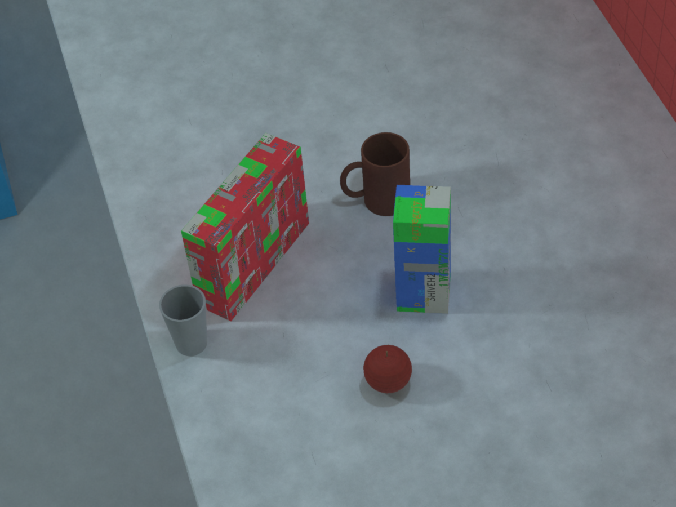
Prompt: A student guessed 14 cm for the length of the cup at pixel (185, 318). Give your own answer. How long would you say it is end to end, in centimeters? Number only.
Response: 10

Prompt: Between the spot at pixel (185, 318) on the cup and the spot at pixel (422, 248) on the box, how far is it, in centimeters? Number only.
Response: 36

